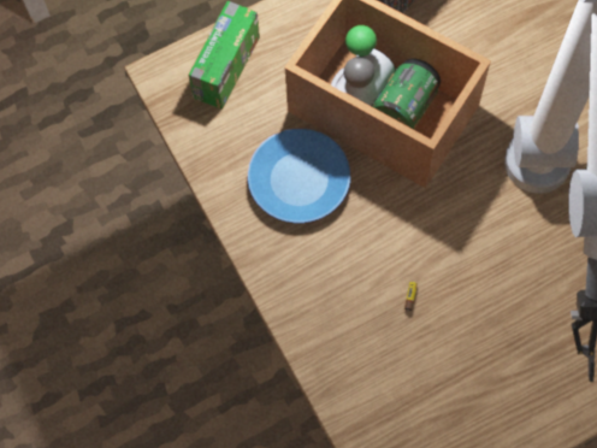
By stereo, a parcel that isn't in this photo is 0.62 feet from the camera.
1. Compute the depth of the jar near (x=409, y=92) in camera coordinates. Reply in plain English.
The depth of the jar near (x=409, y=92) is 7.1 feet.
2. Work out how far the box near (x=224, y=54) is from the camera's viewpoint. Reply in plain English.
The camera depth at the box near (x=224, y=54) is 7.2 feet.
